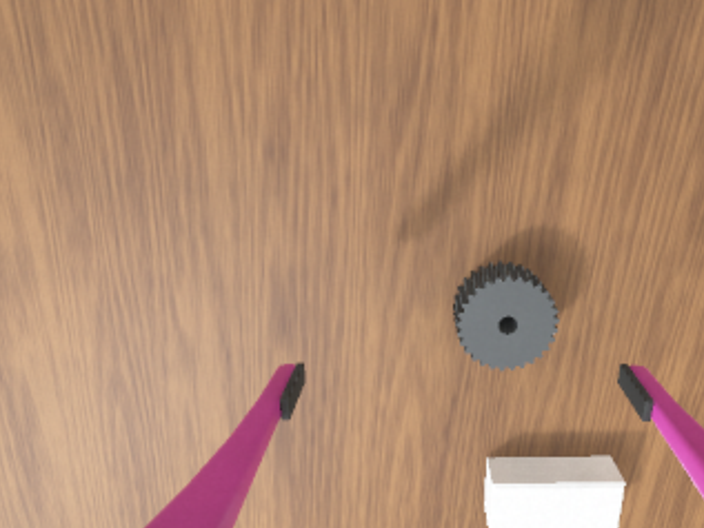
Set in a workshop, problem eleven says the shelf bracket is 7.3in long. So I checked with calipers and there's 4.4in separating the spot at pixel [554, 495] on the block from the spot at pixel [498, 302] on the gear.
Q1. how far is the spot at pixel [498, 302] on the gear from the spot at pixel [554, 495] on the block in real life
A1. 4.4in

